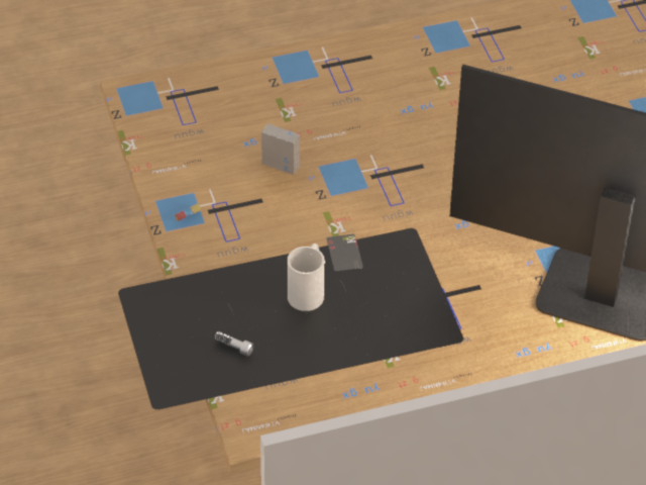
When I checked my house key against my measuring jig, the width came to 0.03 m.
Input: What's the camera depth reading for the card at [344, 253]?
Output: 3.83 m
